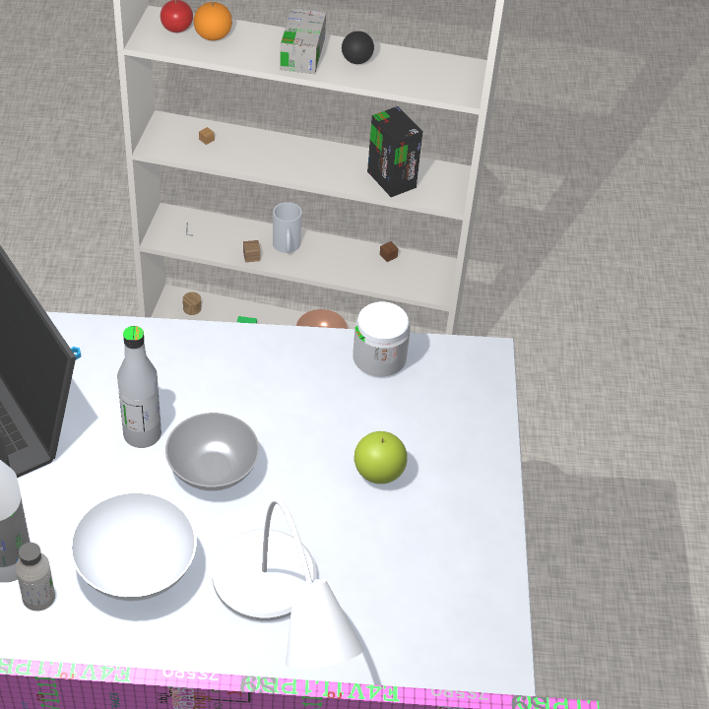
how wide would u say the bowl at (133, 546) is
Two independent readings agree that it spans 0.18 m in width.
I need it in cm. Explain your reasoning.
Physical size: about 18.0 cm (as stated)
Answer: 18.0 cm
